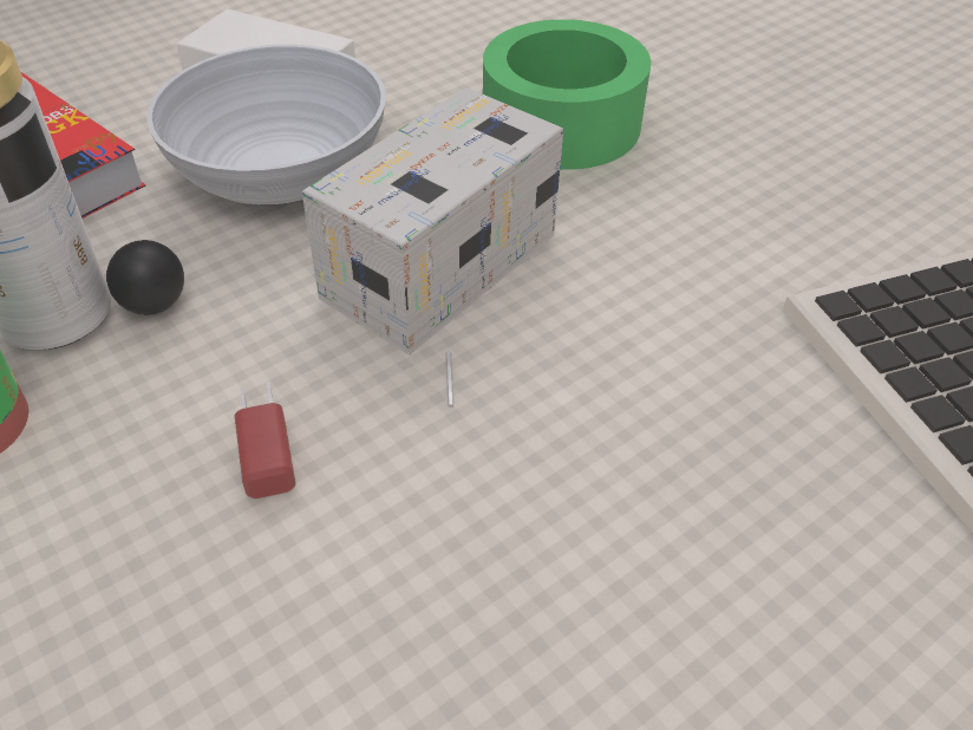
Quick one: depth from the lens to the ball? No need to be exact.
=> 0.47 metres or so.
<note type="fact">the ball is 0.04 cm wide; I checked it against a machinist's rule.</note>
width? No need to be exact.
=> Roughly 0.04 metres. The 0.04 cm figure must have the wrong number or unit.
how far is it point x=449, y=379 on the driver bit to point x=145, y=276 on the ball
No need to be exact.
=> About 0.16 metres.
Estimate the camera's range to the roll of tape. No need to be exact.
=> About 0.63 metres from the camera.
